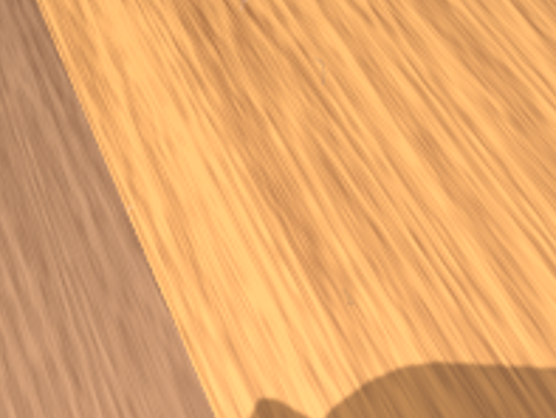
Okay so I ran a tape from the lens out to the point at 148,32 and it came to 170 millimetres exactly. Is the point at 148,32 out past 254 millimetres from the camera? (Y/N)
N
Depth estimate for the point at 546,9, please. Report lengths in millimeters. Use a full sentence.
The point at 546,9 is at a depth of 152 millimetres.
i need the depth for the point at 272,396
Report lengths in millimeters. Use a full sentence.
The distance from the camera to the point at 272,396 is 129 millimetres.
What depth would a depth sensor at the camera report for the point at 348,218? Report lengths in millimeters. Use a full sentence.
The camera is separated from the point at 348,218 by 140 millimetres.
